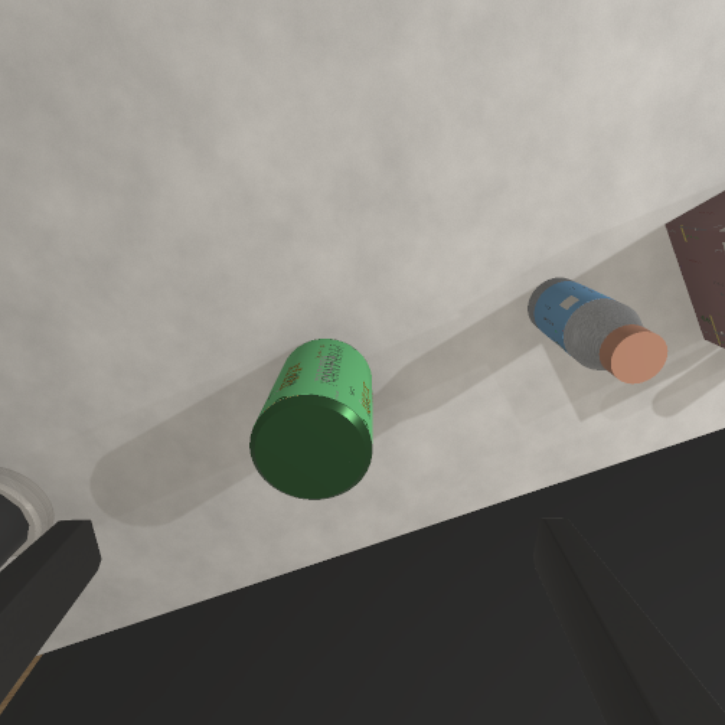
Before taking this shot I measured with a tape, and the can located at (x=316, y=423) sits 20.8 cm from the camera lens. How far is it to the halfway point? 10.4 cm.
